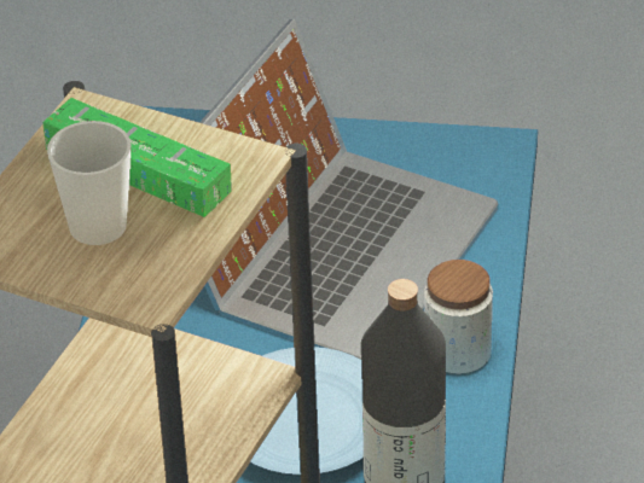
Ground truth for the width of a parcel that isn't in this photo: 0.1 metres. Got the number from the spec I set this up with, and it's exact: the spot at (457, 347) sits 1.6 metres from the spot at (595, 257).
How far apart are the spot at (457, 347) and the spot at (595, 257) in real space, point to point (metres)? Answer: 1.6 metres
